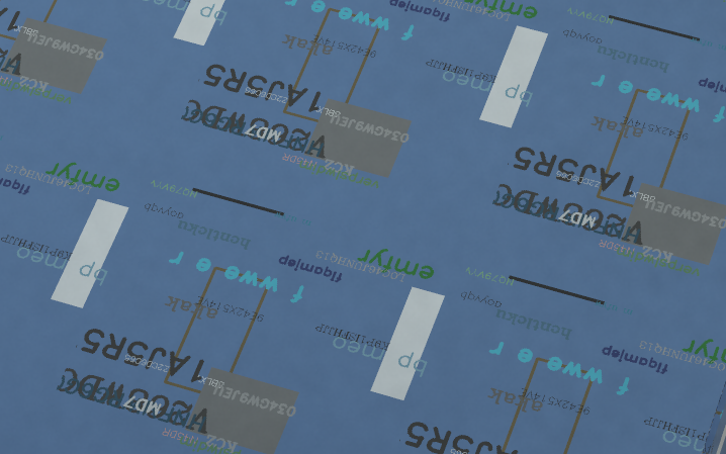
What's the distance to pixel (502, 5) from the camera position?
540 mm.
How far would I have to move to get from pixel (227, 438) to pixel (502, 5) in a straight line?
93 mm.
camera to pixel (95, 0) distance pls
543 mm.
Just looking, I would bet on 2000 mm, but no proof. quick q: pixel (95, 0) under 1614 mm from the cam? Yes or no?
Yes.
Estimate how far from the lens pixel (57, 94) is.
533 mm.
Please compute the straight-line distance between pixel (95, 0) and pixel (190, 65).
21 mm.
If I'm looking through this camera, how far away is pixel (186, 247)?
516 mm.
